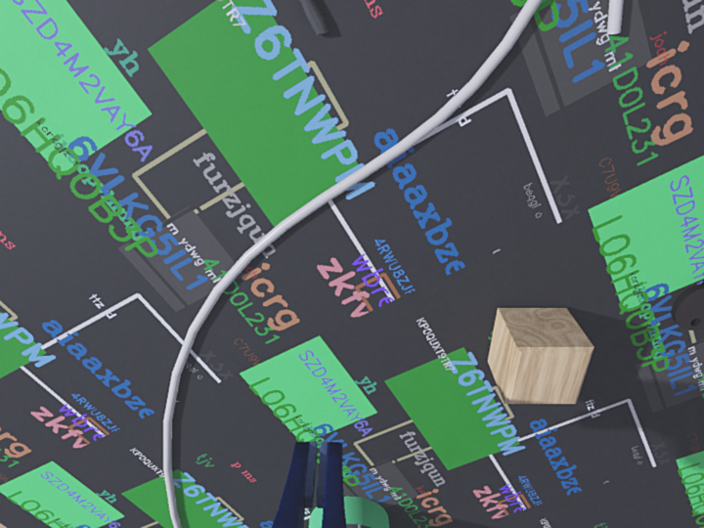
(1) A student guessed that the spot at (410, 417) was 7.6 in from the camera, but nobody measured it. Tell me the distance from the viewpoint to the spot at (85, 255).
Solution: 7 in or so.
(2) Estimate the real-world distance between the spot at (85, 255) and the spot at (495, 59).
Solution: Straight line: 6.3 in.
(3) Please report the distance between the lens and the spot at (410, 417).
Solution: 8.7 in, roughly.
